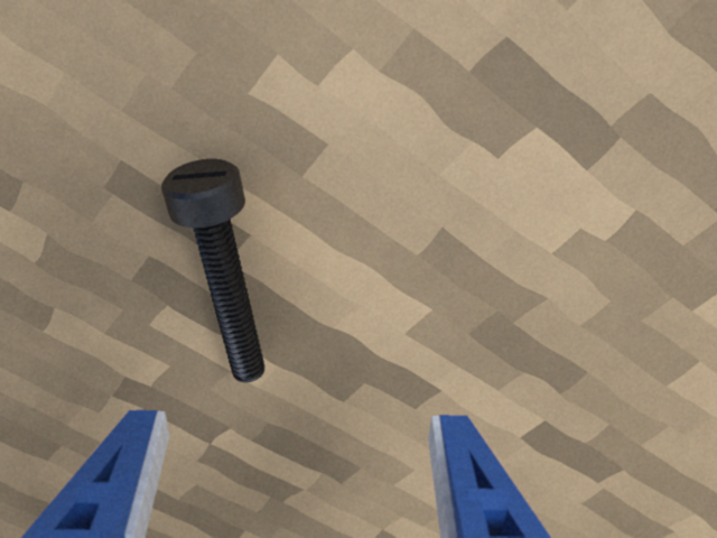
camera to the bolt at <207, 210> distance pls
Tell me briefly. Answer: The bolt at <207, 210> is at a depth of 5.1 inches.
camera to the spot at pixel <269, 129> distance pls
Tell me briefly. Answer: The range from the camera to the spot at pixel <269, 129> is 5.4 inches.
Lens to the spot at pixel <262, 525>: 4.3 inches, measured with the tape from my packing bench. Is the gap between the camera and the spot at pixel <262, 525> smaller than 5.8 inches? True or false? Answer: true
